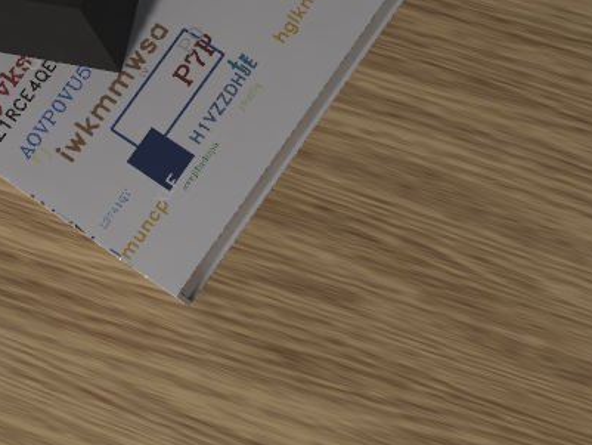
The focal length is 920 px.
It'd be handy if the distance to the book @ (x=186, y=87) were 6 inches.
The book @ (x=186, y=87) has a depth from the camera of 13 inches.
